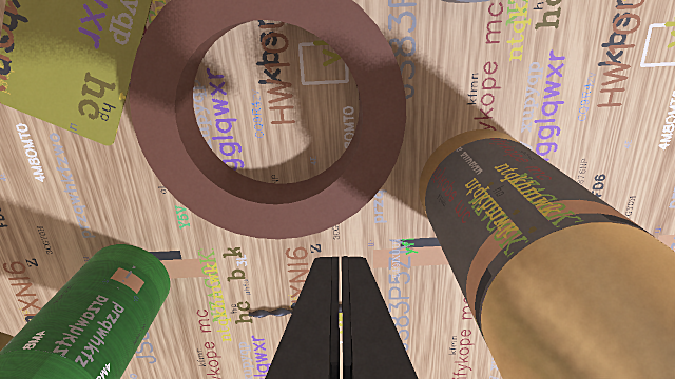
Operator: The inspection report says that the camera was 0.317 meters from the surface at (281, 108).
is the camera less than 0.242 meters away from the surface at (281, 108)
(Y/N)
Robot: N
